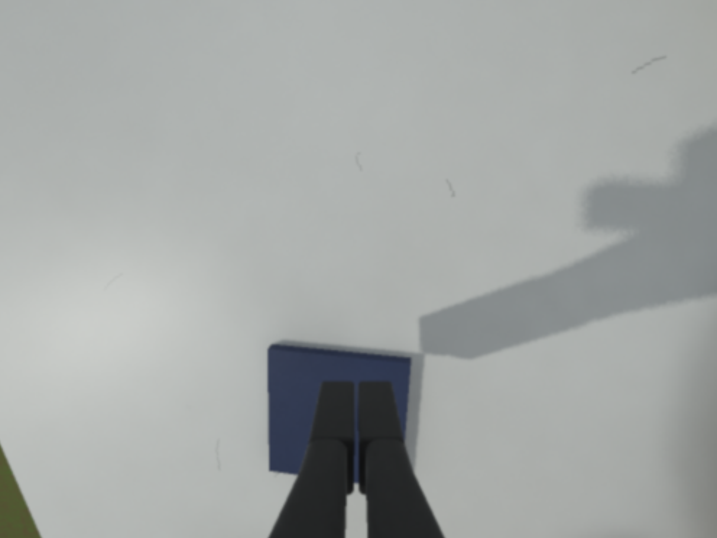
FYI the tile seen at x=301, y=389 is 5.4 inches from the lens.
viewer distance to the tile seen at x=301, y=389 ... 5.4 inches.
